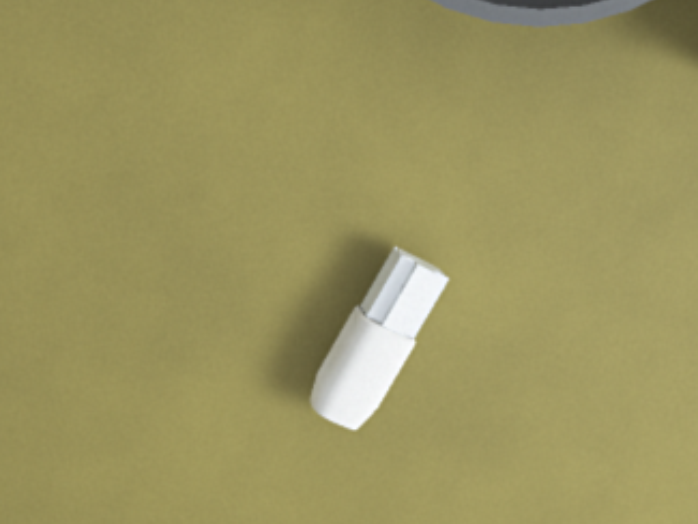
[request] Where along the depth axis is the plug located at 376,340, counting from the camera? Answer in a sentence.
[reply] That's 0.223 m.
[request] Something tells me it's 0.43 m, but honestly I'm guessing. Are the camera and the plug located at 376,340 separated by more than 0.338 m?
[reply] No.
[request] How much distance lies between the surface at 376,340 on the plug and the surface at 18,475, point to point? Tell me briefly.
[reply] Somewhere around 0.082 m.
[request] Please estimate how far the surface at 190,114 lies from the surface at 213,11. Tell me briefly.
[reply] About 0.02 m, straight-line.
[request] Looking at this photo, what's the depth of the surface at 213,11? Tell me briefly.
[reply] Somewhere near 0.209 m.
